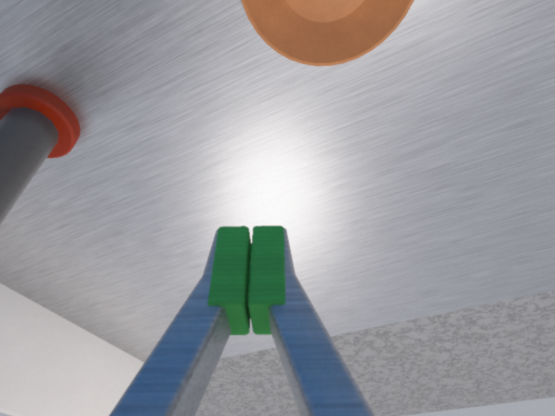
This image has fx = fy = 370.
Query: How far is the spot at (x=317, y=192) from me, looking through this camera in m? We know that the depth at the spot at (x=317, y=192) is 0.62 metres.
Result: 0.62 metres
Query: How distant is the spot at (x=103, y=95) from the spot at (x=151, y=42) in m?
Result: 0.108 metres
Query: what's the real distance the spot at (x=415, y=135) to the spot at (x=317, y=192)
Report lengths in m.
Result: 0.176 metres
